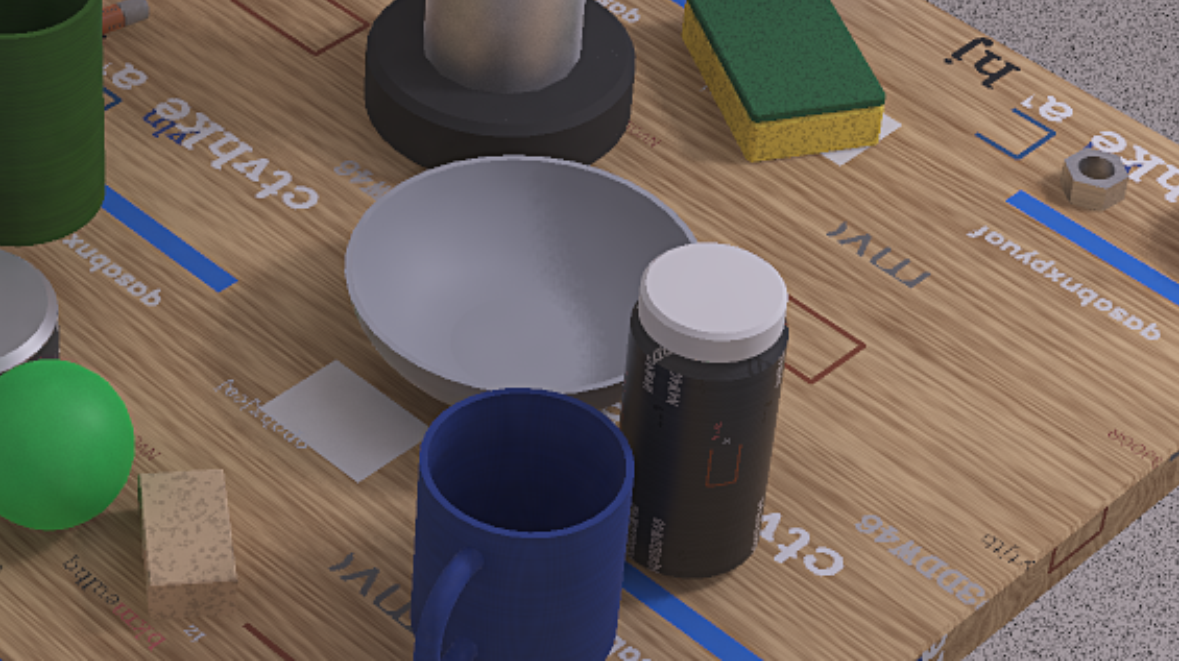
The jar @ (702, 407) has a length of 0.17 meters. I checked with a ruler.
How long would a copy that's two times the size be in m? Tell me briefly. Going by the figure you gave, it's 0.34 meters.
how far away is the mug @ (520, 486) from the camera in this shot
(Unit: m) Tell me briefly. 1.71 meters.
